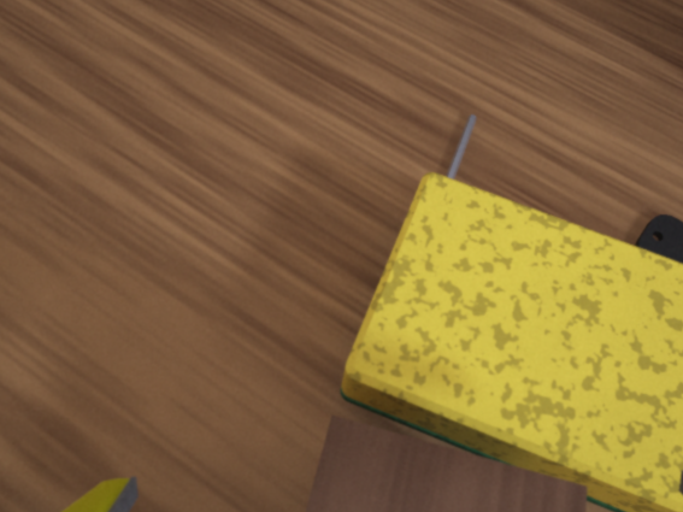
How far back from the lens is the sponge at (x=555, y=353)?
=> ~0.154 meters
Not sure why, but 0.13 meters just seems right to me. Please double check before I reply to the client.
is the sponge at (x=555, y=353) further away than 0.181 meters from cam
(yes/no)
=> no
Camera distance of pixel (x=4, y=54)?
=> ~0.231 meters
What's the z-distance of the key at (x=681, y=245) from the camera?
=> ~0.205 meters
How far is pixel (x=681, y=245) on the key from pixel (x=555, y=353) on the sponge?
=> ~0.089 meters
